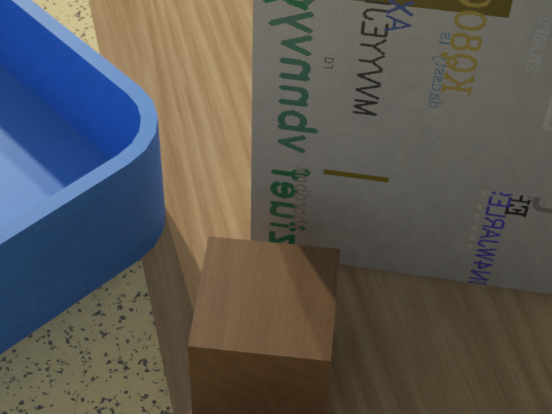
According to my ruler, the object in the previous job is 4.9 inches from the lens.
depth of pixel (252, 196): 10 inches
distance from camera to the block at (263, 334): 9 inches
